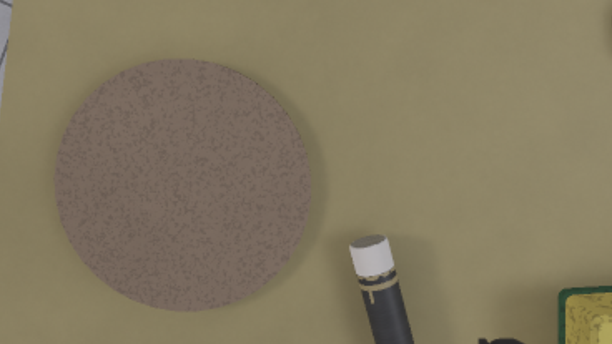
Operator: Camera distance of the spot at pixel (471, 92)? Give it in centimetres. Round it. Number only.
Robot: 23
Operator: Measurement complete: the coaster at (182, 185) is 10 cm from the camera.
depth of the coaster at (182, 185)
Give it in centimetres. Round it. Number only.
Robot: 10
